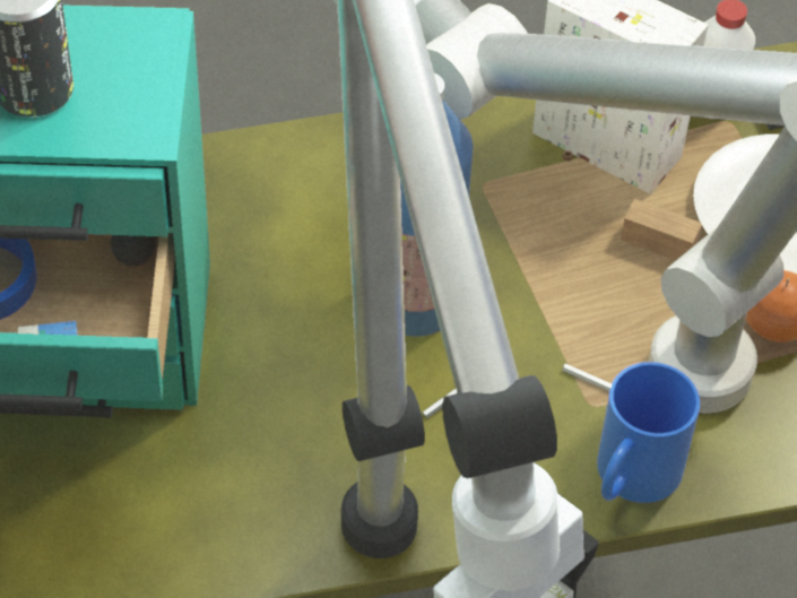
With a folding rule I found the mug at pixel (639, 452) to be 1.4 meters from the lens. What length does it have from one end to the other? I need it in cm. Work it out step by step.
Depth = 140.0 cm, as given
Endpoints: (635, 500), (661, 363)
Span in pixels = √((661 − 635)² + (500 − 363)²) = 139 px
Focal length ≈ 2110 px
True span = depth × span in pixels / focal length = 140.0 × 139 / 2110 = 9.2 cm
